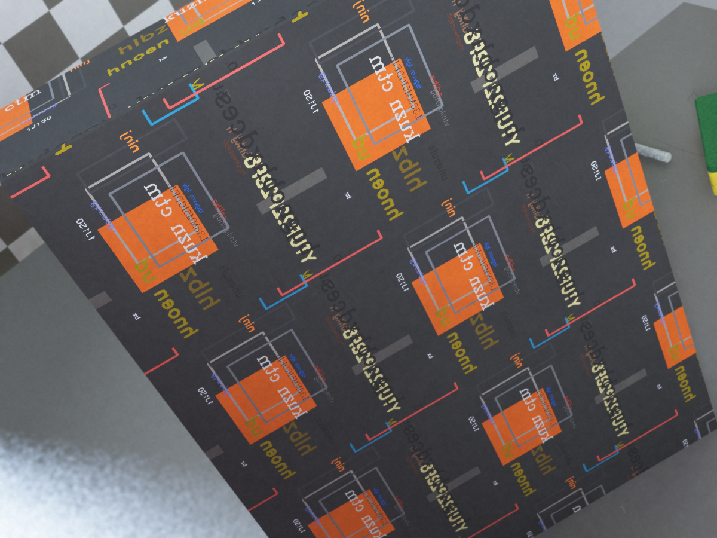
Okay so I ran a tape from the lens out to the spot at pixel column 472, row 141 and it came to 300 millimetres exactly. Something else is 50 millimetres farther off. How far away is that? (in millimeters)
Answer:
350 millimetres
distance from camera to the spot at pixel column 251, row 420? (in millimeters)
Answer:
324 millimetres
